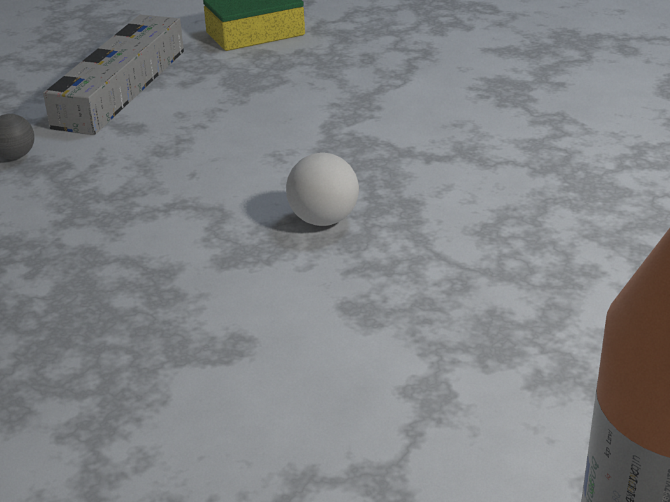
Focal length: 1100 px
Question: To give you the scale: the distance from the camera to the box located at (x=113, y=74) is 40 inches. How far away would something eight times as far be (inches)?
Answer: Going by the figure you gave, it's 320 inches.

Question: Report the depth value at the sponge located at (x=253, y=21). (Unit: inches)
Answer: The distance between the lens and the sponge located at (x=253, y=21) is 45 inches.

